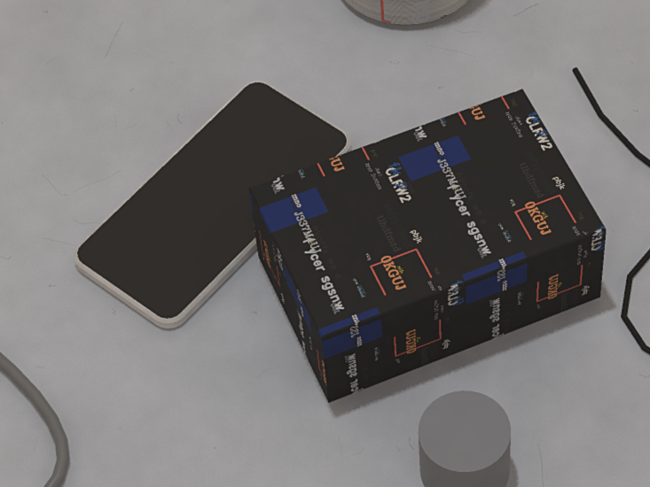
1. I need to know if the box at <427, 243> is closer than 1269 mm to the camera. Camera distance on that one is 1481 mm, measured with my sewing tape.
No.
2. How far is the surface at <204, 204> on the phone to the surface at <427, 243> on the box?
200 mm.
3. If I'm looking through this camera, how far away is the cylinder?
1434 mm.
